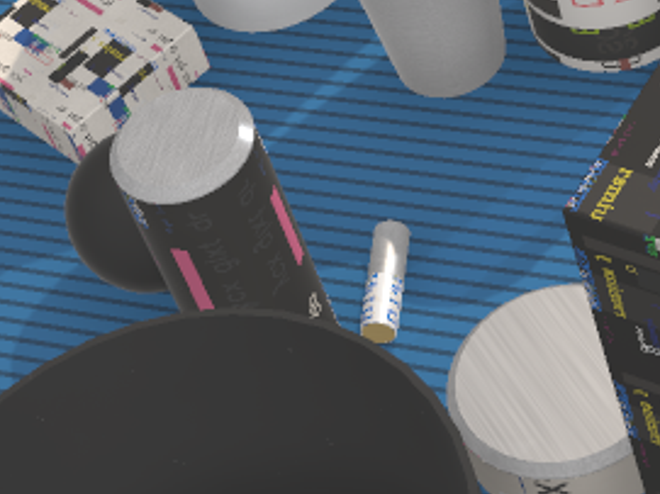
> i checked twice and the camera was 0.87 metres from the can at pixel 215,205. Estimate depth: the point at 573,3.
0.99 metres
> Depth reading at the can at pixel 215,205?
0.87 metres
